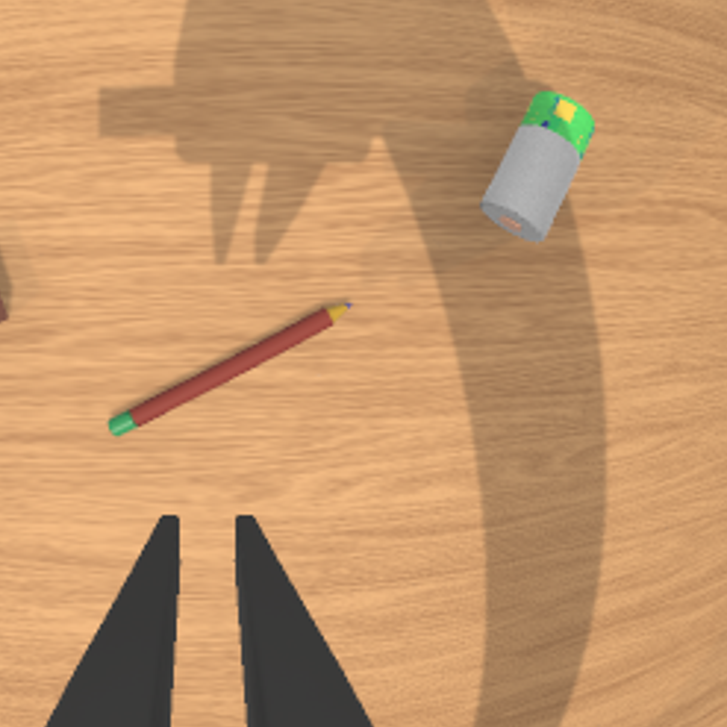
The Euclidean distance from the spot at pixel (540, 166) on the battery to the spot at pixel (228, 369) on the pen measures 16 cm.
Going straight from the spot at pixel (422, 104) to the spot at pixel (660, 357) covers 19.7 cm.
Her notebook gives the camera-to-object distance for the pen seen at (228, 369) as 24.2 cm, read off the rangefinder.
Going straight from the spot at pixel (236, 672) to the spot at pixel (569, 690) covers 23.2 cm.
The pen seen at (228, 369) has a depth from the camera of 24.2 cm.
